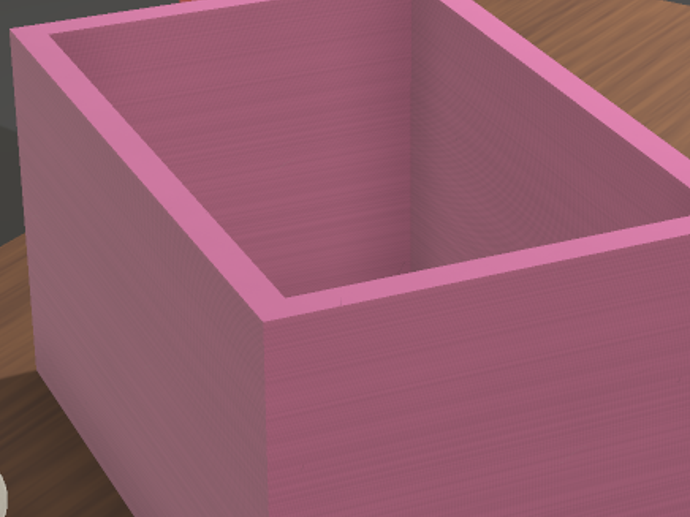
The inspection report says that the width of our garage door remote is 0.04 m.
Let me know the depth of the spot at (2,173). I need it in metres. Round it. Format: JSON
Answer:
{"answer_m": 3.08}
